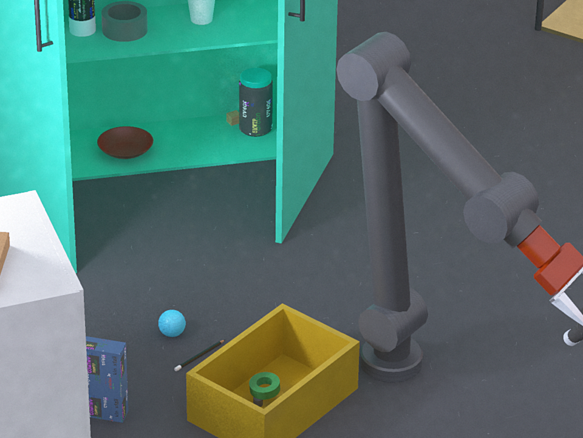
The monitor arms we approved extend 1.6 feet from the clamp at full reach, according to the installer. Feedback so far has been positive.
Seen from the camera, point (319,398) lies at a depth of 14.4 feet.
